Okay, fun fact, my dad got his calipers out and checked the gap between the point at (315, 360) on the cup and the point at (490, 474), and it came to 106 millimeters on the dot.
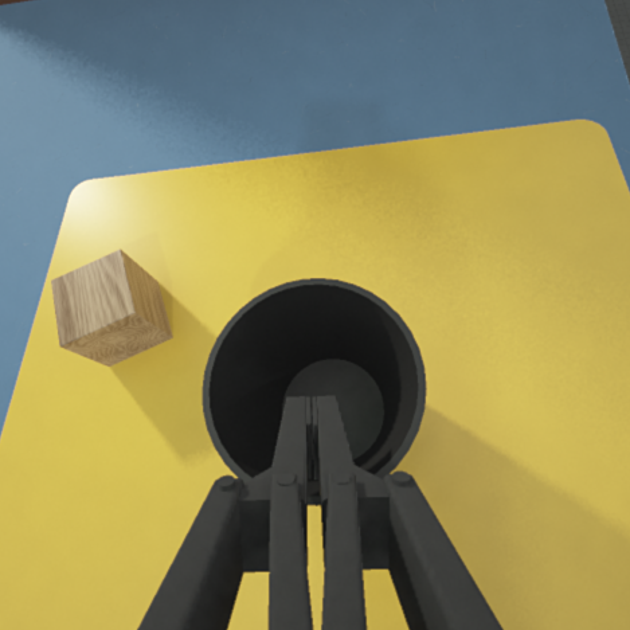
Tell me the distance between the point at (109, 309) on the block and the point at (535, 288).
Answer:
242 millimeters.
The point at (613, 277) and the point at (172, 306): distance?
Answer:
266 millimeters.
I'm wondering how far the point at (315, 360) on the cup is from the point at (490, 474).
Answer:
106 millimeters.
